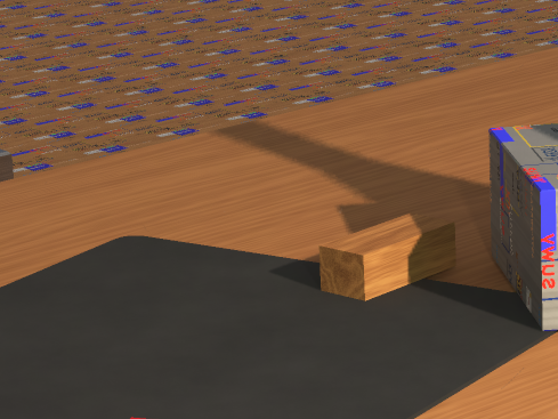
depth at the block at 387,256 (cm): 129
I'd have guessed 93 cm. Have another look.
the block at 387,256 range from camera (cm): 129
